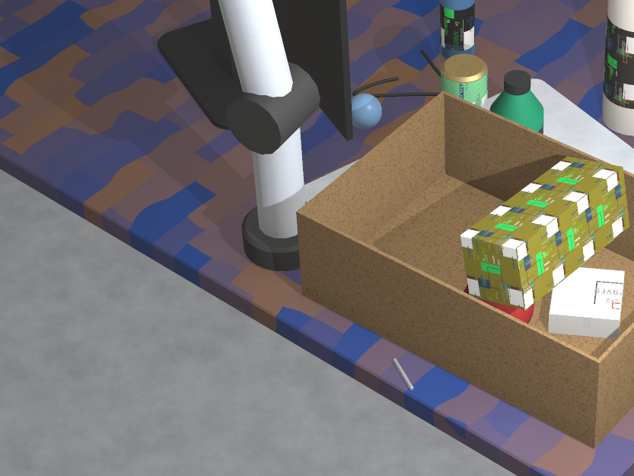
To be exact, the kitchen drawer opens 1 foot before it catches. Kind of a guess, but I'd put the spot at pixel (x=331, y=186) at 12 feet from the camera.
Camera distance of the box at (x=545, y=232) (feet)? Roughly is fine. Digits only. 7
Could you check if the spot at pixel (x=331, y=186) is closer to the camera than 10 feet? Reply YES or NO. YES.
